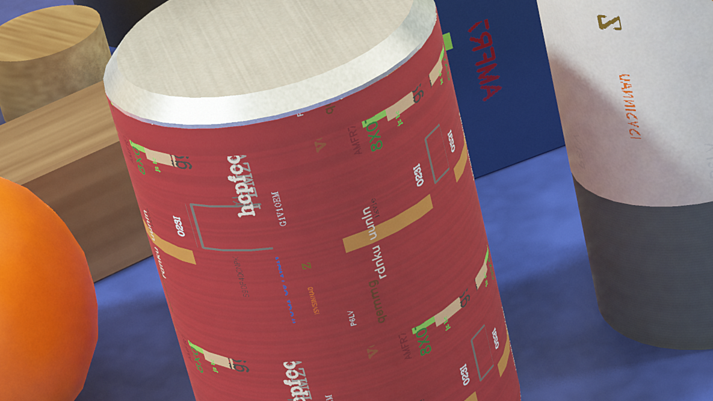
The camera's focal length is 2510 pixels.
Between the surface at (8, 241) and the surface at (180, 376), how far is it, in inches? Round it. 3
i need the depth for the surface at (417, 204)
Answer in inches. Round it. 21
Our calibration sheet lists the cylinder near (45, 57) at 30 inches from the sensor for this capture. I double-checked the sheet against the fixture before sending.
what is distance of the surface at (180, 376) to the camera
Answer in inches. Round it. 25
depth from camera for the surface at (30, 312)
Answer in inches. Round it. 23
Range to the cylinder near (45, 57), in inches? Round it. 30
